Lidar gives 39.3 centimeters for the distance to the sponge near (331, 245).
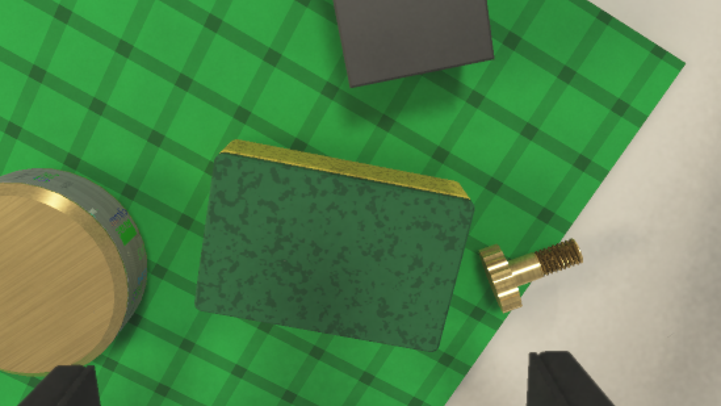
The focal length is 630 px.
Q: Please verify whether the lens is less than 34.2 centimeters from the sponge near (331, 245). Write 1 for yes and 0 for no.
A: 0
